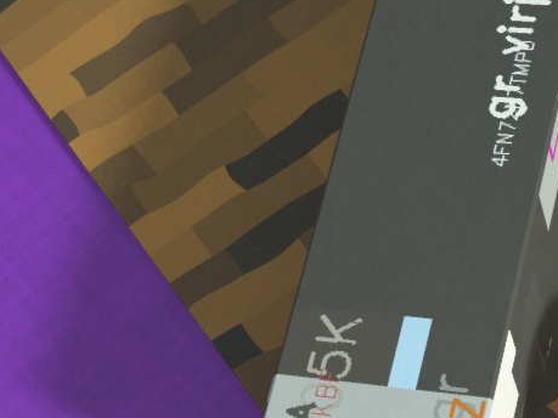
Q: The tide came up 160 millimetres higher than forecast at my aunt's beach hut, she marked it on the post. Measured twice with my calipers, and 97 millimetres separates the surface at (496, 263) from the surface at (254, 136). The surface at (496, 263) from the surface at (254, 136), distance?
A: 97 millimetres
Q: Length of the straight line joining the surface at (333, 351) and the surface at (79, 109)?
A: Roughly 125 millimetres
